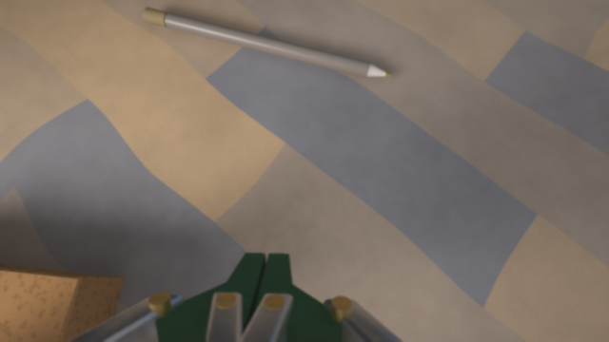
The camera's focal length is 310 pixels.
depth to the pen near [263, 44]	0.17 meters
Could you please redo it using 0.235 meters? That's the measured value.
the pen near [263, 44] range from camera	0.235 meters
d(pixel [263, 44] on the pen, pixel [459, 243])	0.198 meters
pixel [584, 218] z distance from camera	0.202 meters
